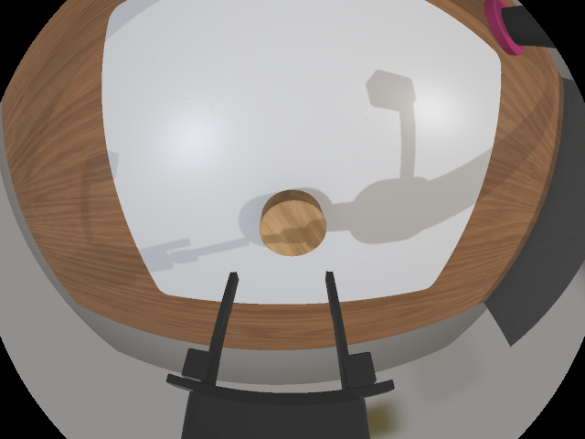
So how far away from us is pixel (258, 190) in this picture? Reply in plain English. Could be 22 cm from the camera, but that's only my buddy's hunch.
Its depth is about 17.6 cm.
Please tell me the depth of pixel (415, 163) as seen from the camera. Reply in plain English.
Depth: 16.7 cm.
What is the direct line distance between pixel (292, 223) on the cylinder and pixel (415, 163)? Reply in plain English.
I'd say 13.9 cm.
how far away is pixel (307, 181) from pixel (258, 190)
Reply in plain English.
Just about 4.6 cm.
